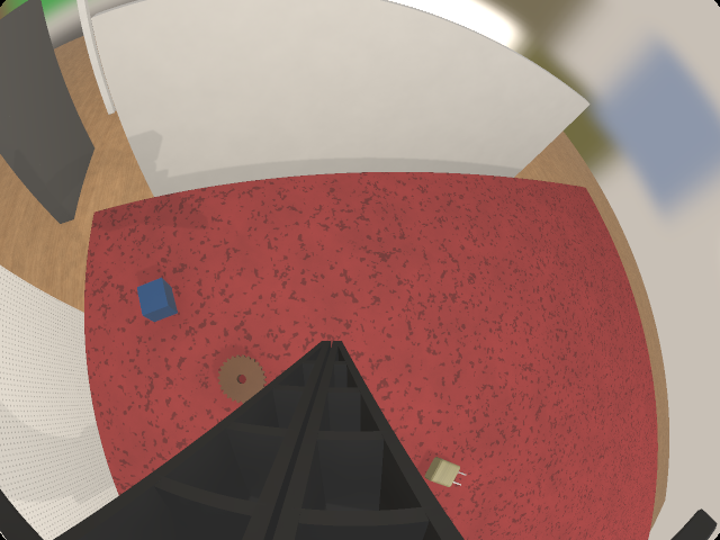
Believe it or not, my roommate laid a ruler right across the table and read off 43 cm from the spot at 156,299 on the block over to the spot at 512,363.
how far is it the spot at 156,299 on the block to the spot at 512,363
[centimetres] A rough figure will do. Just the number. 43
